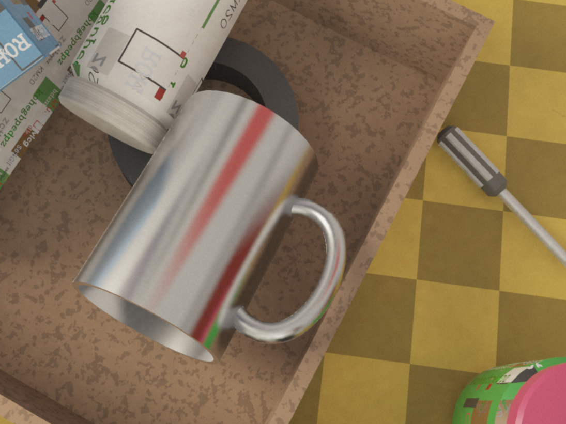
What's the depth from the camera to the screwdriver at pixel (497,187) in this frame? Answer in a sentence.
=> Its depth is about 42.1 centimeters.
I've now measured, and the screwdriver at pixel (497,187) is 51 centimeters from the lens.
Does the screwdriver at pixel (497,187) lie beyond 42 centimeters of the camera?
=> Yes
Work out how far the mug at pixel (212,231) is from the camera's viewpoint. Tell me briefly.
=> 37.3 centimeters.
